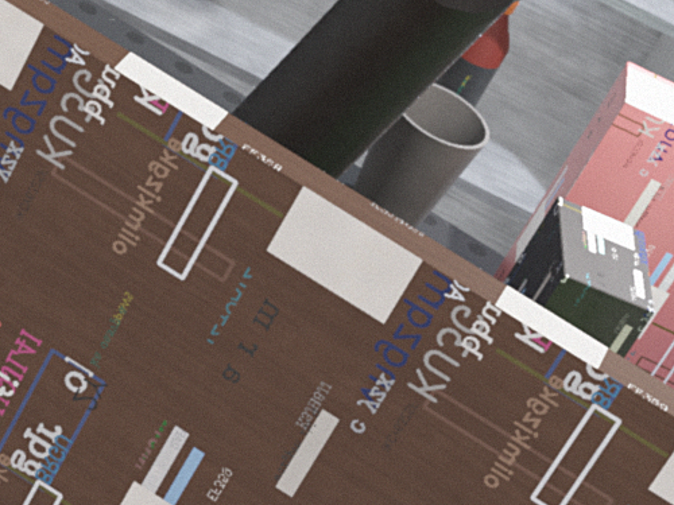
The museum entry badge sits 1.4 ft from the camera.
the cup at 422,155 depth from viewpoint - 7 ft
